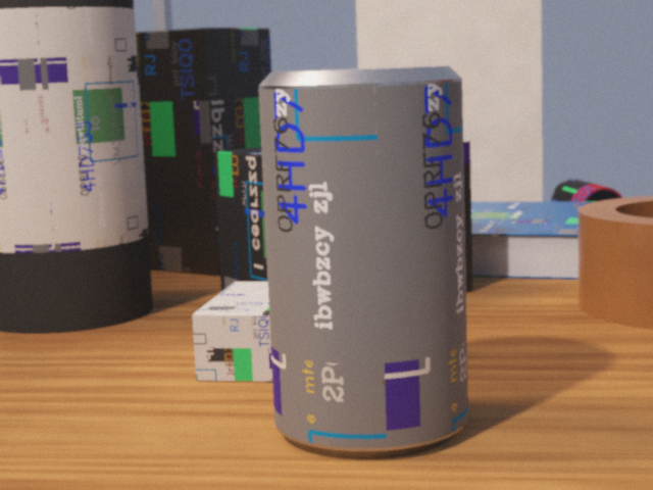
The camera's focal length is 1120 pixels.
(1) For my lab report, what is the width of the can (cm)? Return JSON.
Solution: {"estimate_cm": 6.4}
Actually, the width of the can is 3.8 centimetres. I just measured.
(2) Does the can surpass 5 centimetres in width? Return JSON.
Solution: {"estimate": false}
